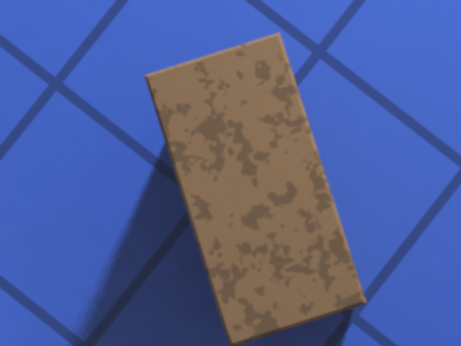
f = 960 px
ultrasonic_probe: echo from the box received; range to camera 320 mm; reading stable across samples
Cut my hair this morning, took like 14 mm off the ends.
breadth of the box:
47 mm
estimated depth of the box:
320 mm
